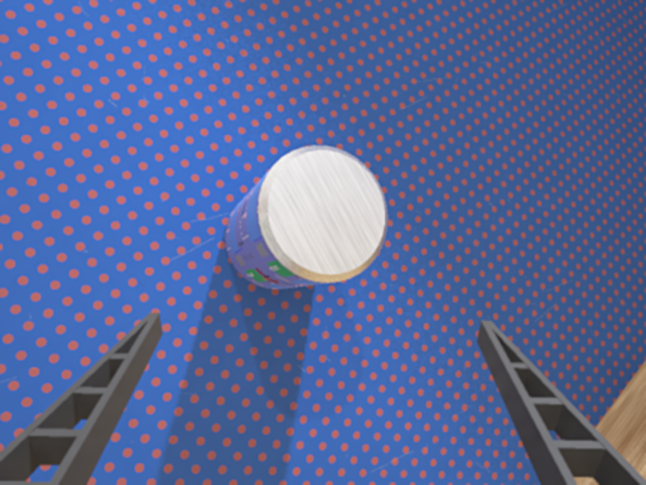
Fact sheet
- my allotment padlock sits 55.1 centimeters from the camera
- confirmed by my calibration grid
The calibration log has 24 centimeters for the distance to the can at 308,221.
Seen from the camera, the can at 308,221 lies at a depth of 24 centimeters.
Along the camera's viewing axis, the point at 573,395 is 43.5 centimeters out.
